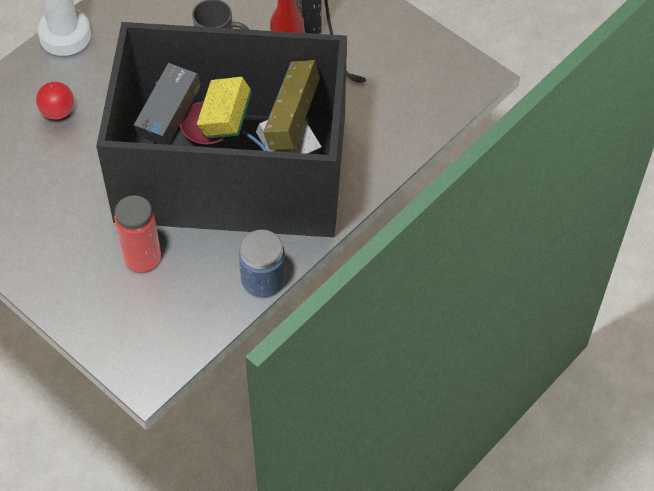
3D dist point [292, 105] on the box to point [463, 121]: 0.38 meters
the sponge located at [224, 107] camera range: 2.3 meters
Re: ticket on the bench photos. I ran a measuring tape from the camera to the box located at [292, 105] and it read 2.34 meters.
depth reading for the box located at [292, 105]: 2.34 meters
